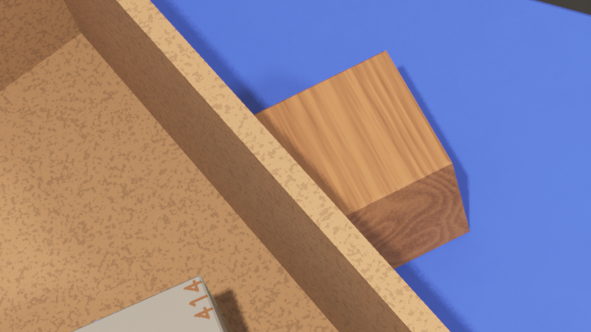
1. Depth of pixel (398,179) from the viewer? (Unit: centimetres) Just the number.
61.2
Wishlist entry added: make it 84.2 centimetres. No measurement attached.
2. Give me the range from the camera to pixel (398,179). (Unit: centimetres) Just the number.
61.2
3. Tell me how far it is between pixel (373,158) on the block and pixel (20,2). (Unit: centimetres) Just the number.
16.4
